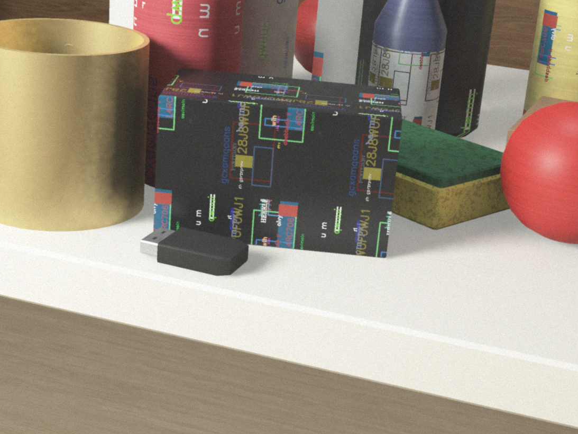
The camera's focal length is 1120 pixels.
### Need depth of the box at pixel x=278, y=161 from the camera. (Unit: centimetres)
55.6

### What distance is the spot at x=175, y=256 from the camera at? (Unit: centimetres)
53.7

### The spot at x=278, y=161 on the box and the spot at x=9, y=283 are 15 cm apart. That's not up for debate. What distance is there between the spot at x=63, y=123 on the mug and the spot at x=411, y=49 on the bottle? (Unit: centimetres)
26

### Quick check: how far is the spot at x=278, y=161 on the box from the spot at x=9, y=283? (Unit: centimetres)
15

